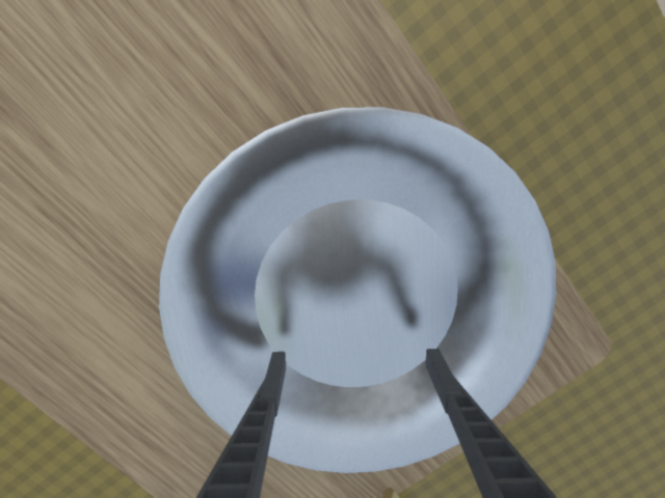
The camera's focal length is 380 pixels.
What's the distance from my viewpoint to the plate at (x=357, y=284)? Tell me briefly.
About 0.184 m.
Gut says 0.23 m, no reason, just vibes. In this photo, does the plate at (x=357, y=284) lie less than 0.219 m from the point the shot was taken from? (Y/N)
Y
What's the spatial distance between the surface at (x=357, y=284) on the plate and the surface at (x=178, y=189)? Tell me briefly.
Just about 0.094 m.
